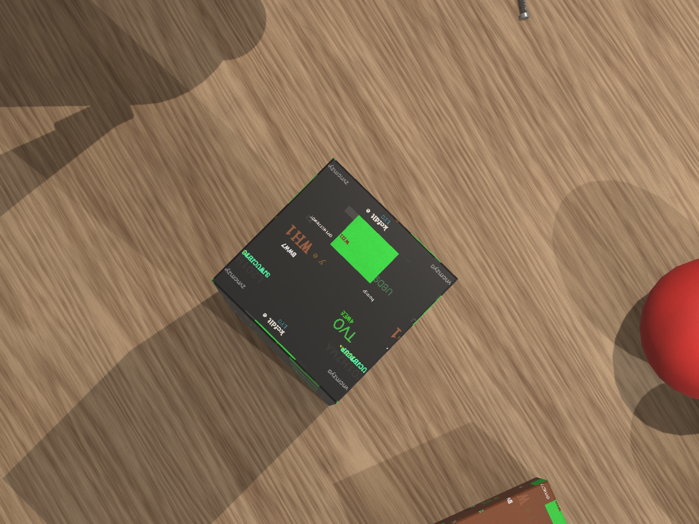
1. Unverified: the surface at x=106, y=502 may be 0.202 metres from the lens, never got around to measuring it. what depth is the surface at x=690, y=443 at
0.753 metres.
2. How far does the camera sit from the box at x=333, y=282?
0.573 metres.
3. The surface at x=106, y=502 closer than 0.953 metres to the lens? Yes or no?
Yes.
